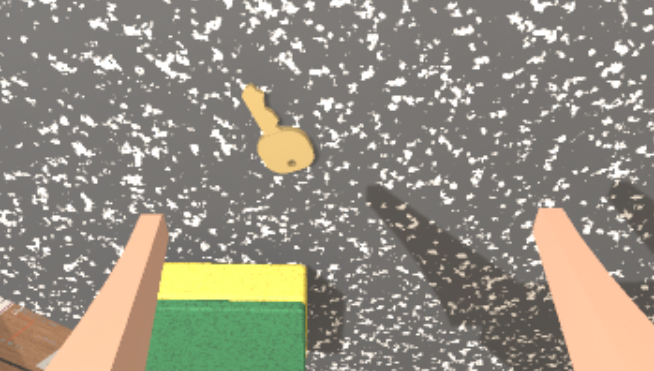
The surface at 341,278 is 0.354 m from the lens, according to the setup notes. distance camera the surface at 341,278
0.354 m
